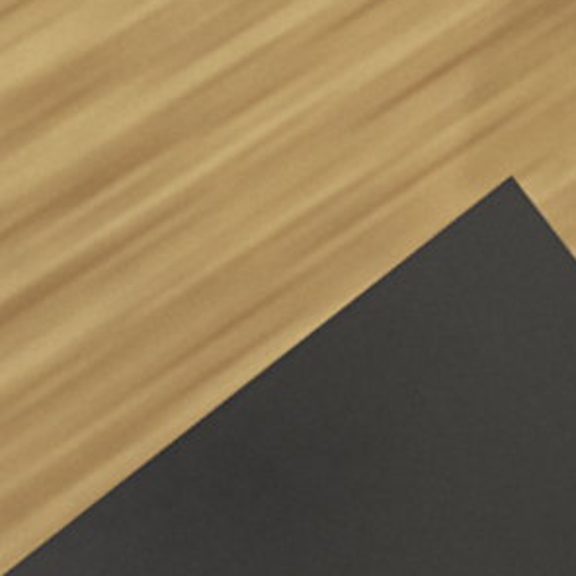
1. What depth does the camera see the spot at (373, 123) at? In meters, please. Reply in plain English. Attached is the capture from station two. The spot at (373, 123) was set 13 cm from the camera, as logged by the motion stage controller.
I'll go with the given 0.13 metres.
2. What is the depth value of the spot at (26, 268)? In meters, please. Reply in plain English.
The camera is 0.126 metres from the spot at (26, 268).
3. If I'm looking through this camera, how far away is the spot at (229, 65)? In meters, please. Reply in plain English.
The camera is 0.129 metres from the spot at (229, 65).
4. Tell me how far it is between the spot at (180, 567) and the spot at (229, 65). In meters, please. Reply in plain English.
I get 0.075 metres.
